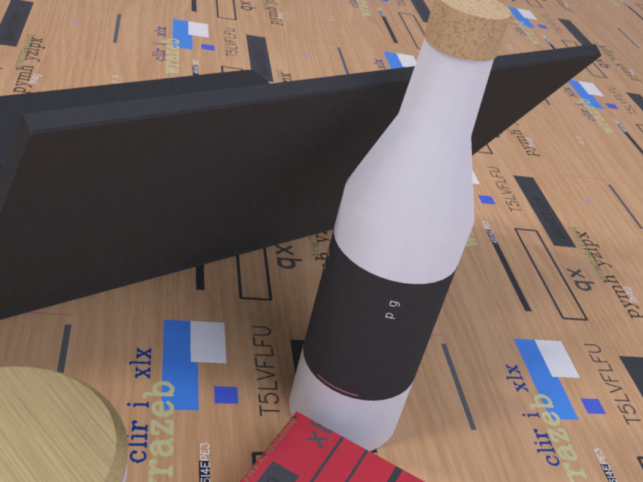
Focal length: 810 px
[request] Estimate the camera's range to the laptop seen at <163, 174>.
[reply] Depth: 34.8 cm.
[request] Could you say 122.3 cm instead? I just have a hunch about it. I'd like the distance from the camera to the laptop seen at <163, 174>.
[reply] About 34.8 cm from the camera.
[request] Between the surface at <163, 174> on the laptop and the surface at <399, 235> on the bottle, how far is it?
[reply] I'd say 10.4 cm.
